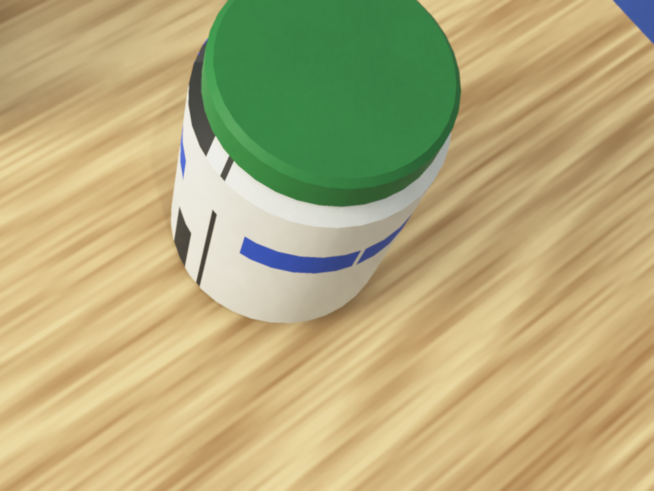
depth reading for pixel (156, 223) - 36.5 cm
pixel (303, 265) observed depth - 30.5 cm
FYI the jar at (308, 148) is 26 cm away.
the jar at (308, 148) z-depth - 26 cm
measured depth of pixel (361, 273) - 32.4 cm
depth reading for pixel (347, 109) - 26.7 cm
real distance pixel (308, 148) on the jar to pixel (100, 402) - 12.3 cm
